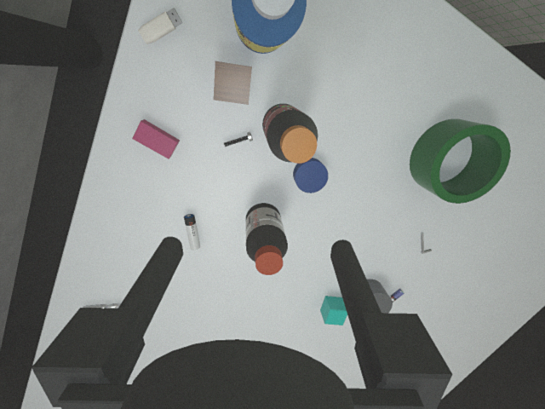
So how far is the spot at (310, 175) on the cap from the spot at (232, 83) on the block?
143 millimetres

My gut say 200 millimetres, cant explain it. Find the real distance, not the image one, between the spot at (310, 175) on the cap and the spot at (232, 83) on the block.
143 millimetres

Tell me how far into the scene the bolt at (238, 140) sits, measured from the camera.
337 millimetres

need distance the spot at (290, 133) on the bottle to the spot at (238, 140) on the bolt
121 millimetres

